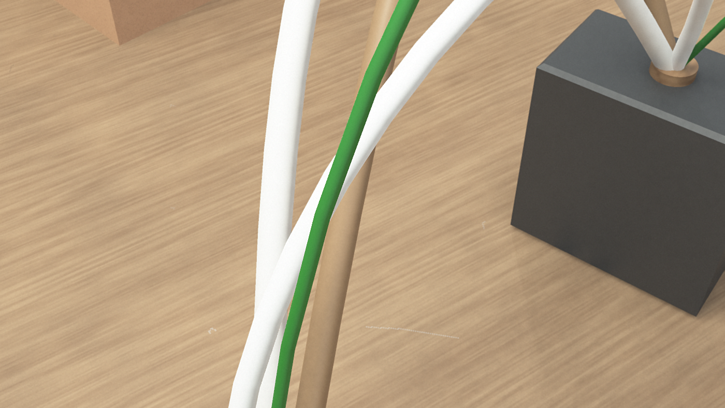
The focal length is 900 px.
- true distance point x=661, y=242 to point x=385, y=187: 0.141 meters
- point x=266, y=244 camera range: 0.234 meters
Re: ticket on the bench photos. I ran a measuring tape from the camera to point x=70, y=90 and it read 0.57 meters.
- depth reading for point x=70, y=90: 0.57 meters
